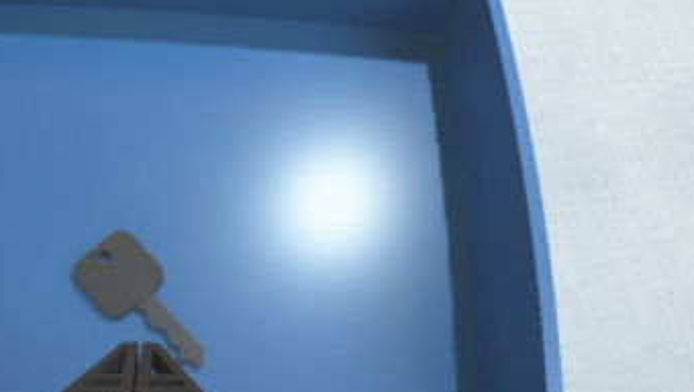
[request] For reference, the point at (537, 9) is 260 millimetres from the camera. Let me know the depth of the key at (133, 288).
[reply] roughly 174 millimetres
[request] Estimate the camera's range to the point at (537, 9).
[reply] 260 millimetres
